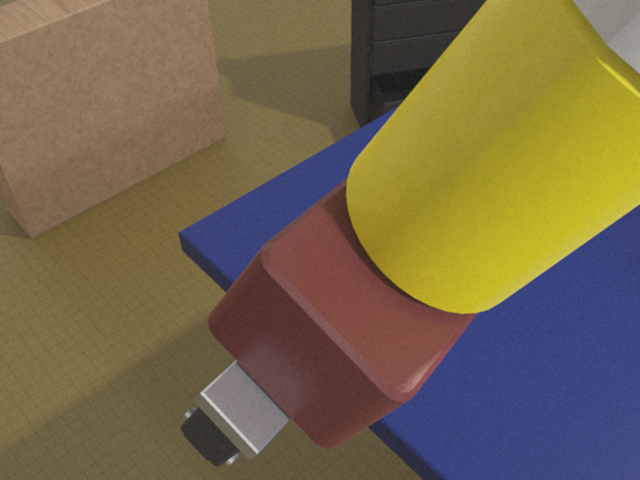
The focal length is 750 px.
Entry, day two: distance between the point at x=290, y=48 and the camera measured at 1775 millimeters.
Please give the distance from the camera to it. The camera is 1775 millimeters from the point at x=290, y=48.
